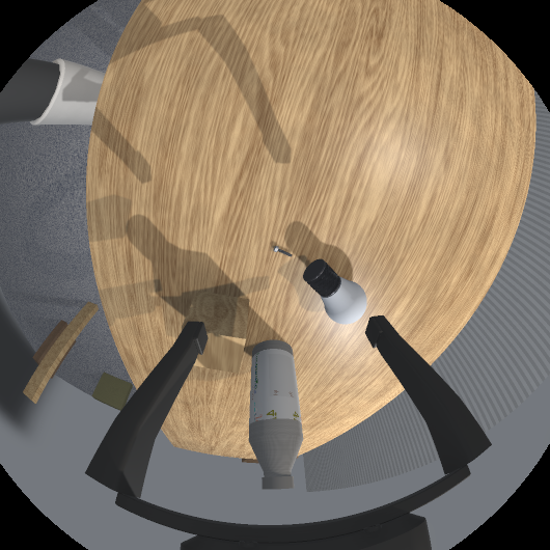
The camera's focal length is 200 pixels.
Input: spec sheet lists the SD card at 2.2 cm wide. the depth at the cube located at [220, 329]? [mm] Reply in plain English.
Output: About 170 mm.
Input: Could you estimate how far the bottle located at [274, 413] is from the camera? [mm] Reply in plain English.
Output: Close to 165 mm.
